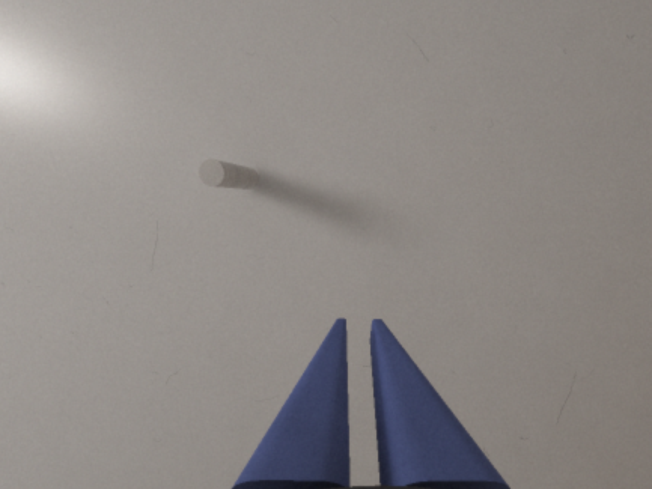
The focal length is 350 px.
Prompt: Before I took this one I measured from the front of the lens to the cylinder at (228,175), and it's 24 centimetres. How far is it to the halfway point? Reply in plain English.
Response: Going by the figure you gave, it's 12 centimetres.

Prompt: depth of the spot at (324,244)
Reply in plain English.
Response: Depth: 28.3 centimetres.

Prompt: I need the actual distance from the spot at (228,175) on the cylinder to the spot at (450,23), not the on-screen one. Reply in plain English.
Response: 18.8 centimetres

